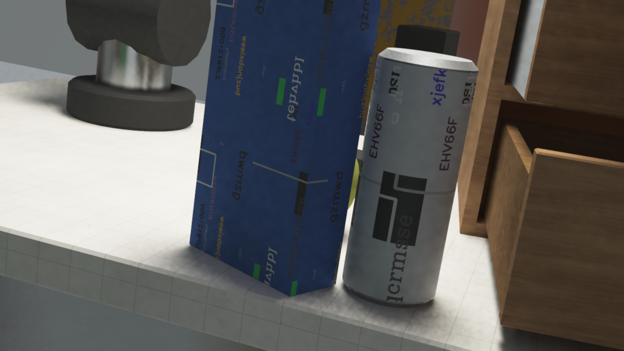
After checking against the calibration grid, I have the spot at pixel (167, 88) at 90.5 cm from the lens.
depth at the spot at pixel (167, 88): 90.5 cm
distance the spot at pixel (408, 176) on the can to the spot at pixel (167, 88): 51.5 cm
